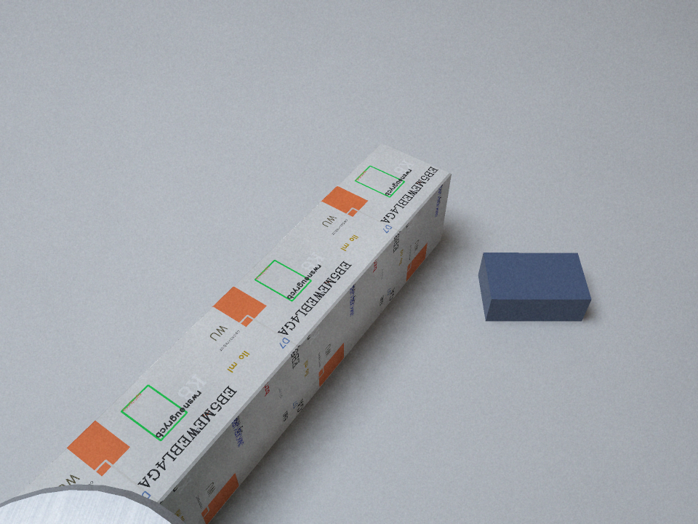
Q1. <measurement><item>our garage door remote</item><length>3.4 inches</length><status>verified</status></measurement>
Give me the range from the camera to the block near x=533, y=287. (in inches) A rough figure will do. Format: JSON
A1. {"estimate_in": 11}

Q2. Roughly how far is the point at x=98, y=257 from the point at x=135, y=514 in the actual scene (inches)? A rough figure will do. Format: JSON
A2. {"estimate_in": 8}

